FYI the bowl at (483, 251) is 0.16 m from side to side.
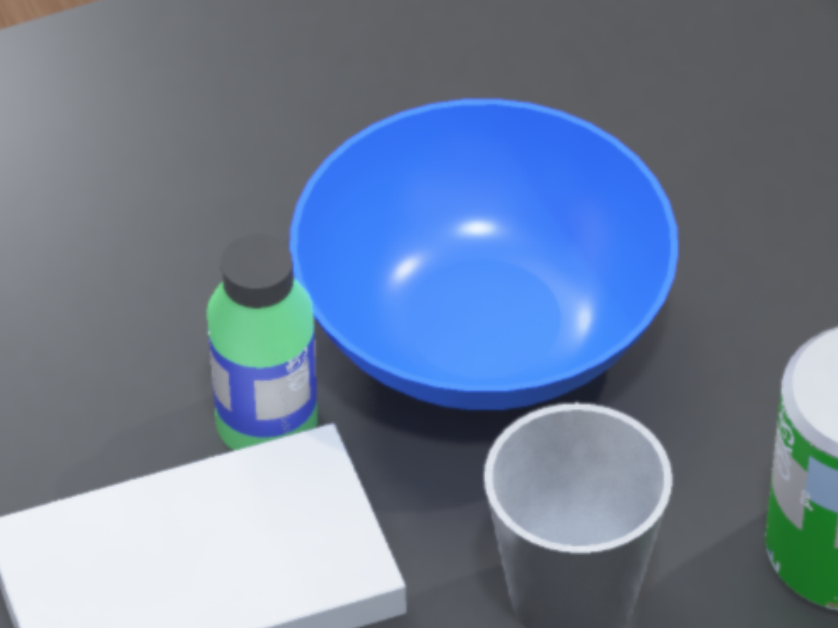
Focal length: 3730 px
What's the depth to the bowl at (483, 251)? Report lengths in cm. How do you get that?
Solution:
True size = 16.0 cm, as given
Opposite edges: (292, 254), (676, 254)
Apparent size = 676 - 292 = 384 px
Distance = focal length × true size / apparent size = 3730 × 16.0 / 384 = 155.4 cm
